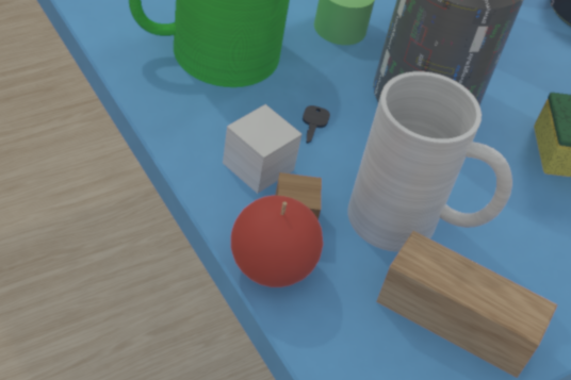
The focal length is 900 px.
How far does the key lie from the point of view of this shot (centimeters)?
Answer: 70.6 cm
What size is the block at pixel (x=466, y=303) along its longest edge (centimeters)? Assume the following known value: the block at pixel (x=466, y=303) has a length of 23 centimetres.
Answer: 23 cm
